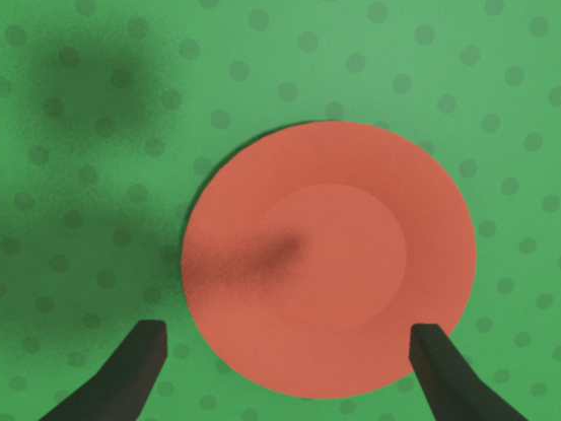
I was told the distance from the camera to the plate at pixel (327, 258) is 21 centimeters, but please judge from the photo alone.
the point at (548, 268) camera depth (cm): 27
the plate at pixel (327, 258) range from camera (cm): 26
